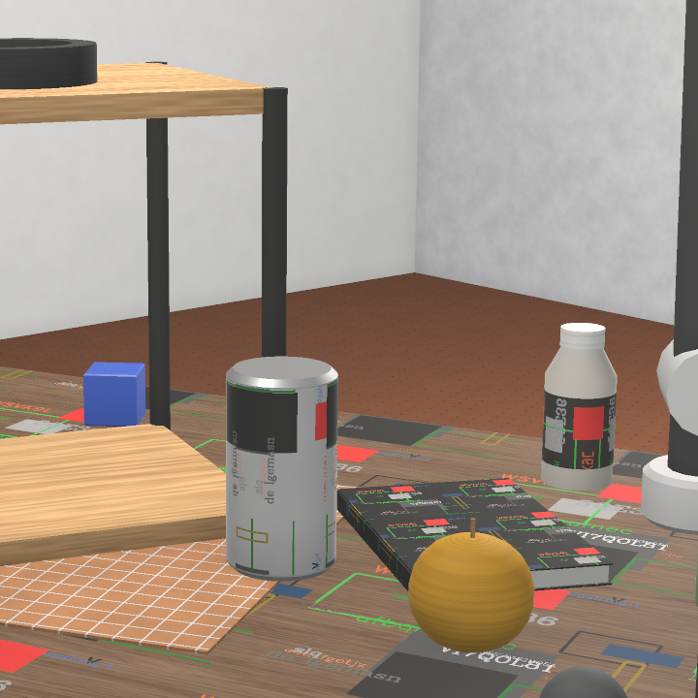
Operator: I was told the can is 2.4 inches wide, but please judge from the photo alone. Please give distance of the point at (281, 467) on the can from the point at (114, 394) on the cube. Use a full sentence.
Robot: The 3D distance between the point at (281, 467) on the can and the point at (114, 394) on the cube comes to 14.8 inches.
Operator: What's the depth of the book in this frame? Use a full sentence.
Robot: Relative to the camera, the book sits at a depth of 46.5 inches.
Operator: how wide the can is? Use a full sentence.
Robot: In reality, the can is 2.5 inches wide.
